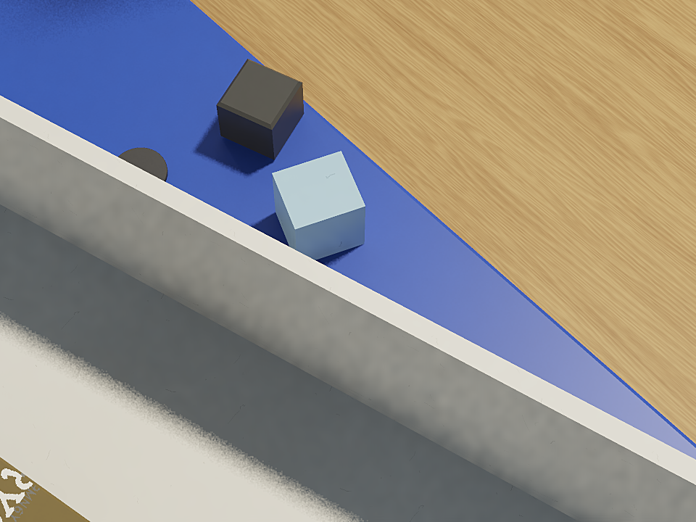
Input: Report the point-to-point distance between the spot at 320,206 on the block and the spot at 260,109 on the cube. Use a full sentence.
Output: The direct distance between the spot at 320,206 on the block and the spot at 260,109 on the cube works out to 4.8 cm.
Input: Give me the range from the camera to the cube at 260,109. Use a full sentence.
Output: Seen from the camera, the cube at 260,109 lies at a depth of 48.7 cm.
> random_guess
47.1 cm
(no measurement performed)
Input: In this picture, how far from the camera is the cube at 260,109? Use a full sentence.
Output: The cube at 260,109 is at a depth of 48.7 cm.
